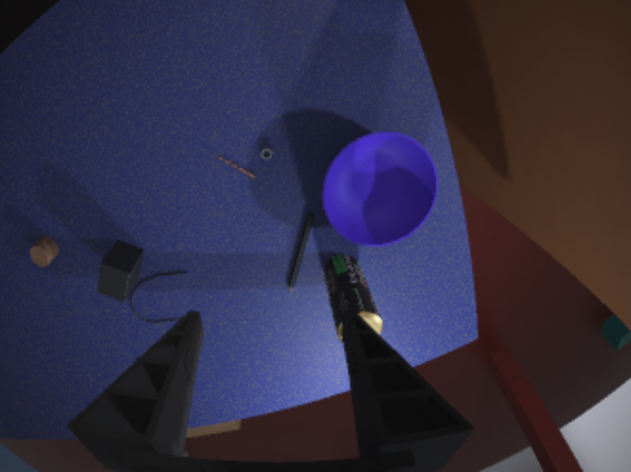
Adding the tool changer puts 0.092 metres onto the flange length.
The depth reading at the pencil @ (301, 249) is 0.46 metres.
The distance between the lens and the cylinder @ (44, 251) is 0.392 metres.
